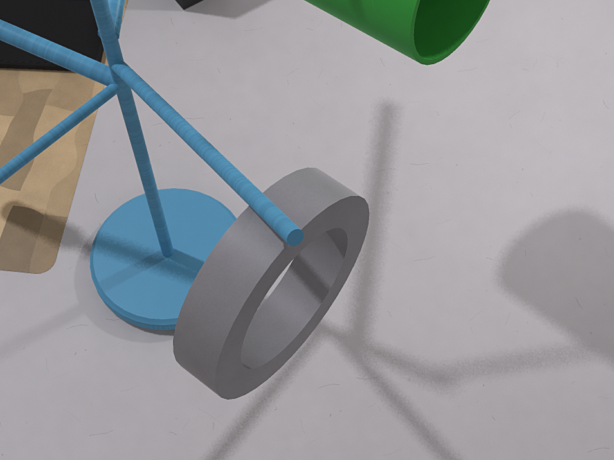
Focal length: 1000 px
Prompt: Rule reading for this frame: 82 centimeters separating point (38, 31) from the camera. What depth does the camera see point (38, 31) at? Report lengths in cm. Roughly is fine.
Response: 82 centimeters.

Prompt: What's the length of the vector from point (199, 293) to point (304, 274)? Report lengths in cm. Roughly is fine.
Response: 9 centimeters.

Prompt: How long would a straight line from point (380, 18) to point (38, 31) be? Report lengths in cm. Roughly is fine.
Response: 42 centimeters.

